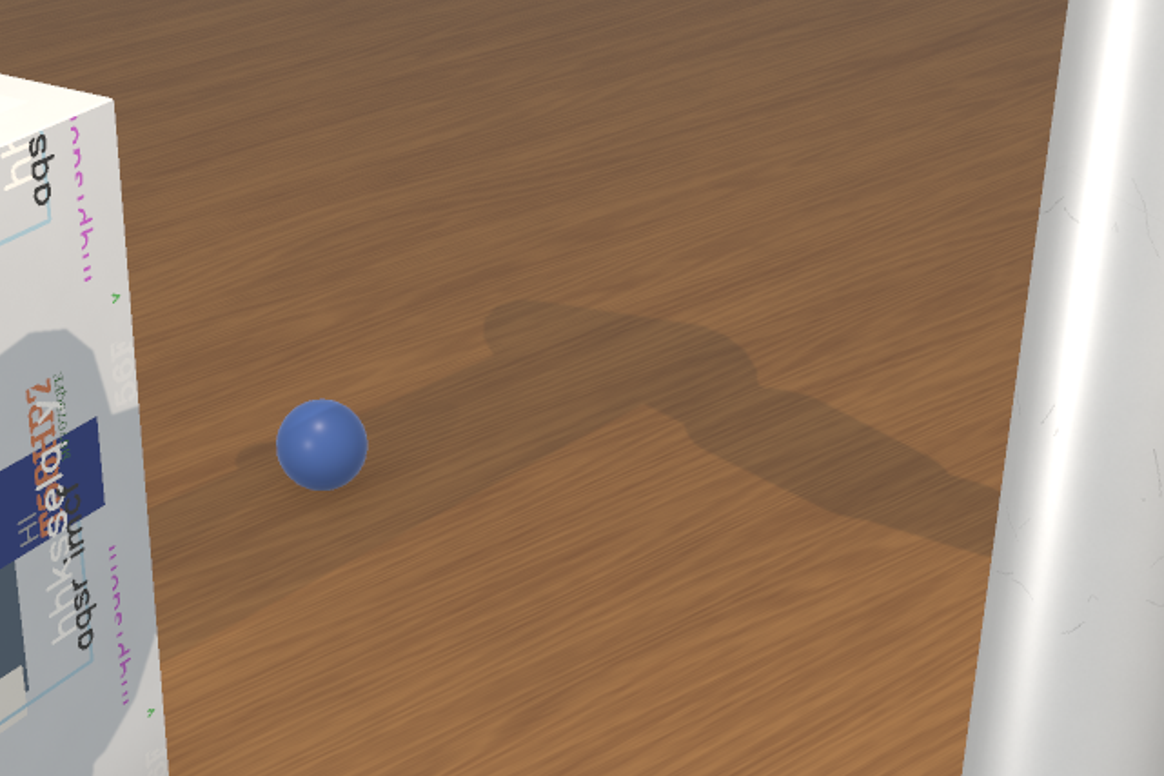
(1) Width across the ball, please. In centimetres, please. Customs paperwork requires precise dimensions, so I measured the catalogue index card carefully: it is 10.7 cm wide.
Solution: 4.1 cm
